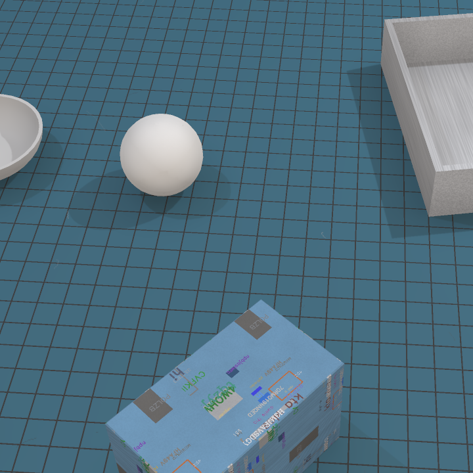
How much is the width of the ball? About 6.5 centimeters.
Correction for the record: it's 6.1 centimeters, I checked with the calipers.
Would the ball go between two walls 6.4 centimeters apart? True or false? True.
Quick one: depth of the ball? That's 66.6 centimeters.
